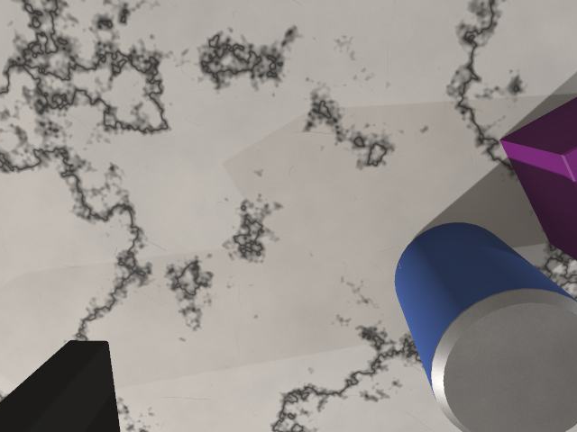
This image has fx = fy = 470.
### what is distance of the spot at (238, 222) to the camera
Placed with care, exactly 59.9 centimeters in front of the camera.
59.9 centimeters

